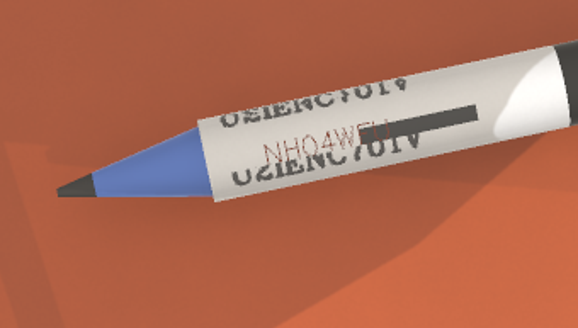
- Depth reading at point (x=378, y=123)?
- 0.642 m
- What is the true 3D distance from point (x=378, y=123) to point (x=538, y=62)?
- 0.035 m
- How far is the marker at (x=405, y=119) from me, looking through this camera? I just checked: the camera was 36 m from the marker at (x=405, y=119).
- It looks closer to 0.642 m, so I'd double-check that 36 m.
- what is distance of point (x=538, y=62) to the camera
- 0.645 m
